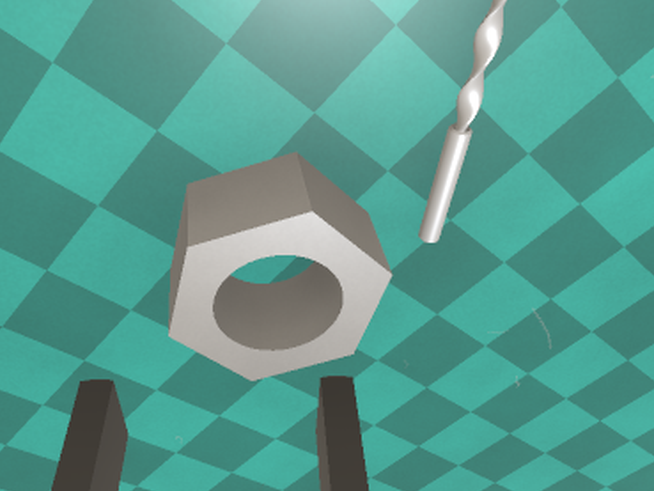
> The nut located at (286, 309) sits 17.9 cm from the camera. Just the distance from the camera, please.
17.9 cm.
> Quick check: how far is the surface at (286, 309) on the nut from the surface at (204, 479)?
11.3 cm.
